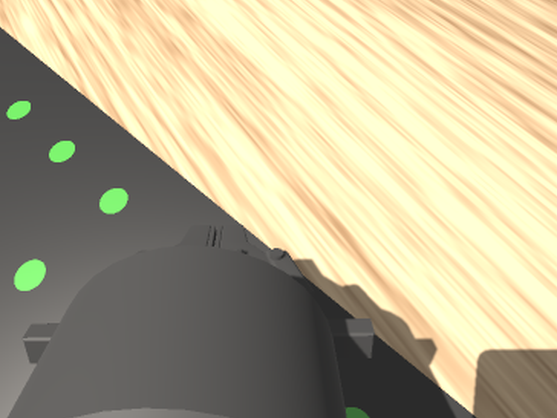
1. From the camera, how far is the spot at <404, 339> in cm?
The depth is 21.2cm.
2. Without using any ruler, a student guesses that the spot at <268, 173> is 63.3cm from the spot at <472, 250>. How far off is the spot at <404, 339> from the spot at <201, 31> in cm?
It comes to 24.3cm.
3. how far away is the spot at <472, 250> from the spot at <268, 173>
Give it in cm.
That's roughly 11.2cm.
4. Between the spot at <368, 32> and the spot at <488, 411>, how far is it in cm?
Approximately 22.9cm.
